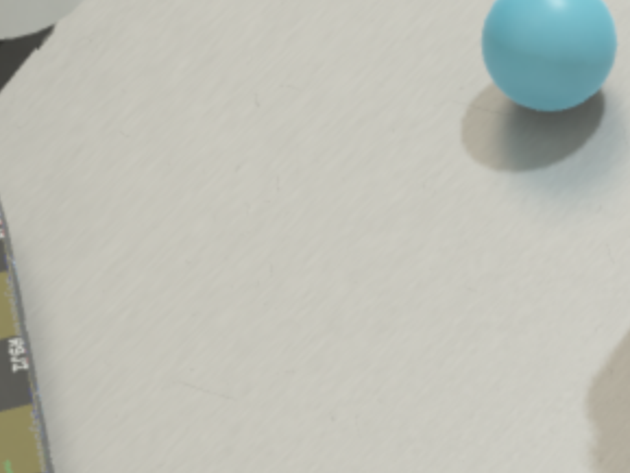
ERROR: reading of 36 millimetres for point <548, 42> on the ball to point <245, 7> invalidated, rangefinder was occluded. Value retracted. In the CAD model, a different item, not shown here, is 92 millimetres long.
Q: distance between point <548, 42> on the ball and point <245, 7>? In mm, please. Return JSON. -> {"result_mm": 149}
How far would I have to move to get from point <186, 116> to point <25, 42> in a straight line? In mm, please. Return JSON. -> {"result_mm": 428}
